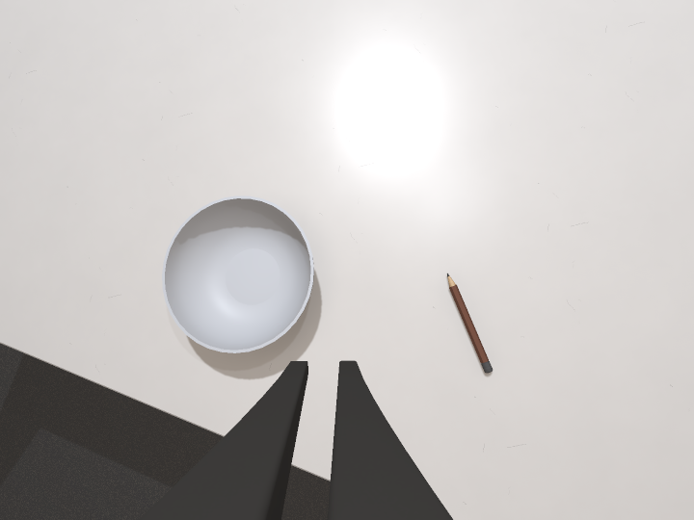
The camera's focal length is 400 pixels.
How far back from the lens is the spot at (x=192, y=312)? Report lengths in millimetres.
425
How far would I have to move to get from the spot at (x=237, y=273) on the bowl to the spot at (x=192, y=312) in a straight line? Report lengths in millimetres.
63
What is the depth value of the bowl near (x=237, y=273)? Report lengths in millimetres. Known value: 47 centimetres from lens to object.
470
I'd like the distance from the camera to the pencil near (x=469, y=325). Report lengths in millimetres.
425
